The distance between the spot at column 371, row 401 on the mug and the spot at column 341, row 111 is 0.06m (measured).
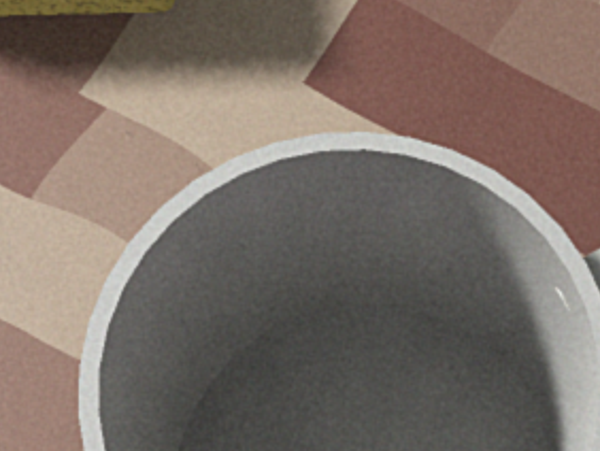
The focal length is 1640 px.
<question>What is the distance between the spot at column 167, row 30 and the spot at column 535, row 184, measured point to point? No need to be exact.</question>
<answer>0.08m.</answer>
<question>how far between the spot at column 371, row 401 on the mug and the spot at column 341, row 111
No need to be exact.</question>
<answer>0.06m.</answer>
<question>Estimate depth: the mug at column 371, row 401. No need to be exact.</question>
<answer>0.3m.</answer>
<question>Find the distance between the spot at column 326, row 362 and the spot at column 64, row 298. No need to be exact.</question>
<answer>0.05m.</answer>
